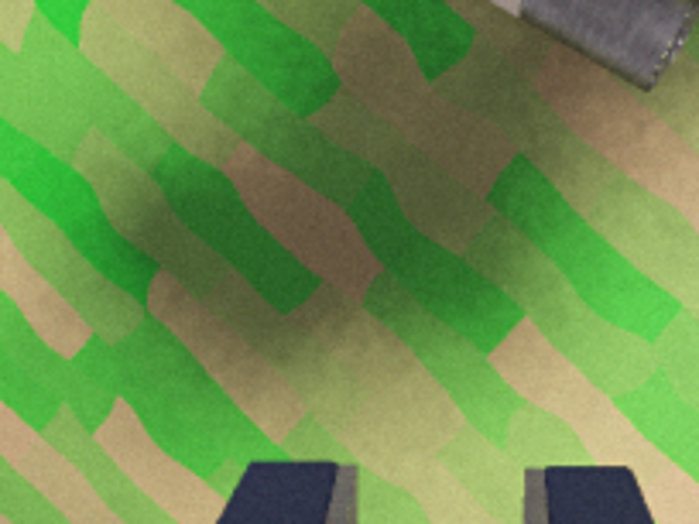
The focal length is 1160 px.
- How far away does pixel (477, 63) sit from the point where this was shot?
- ~14.8 in
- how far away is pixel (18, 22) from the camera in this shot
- ~17.7 in
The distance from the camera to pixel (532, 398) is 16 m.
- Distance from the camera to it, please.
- That 16 m doesn't fit this picture. I'd estimate 15.8 in.
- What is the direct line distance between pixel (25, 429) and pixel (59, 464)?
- ~0.8 in
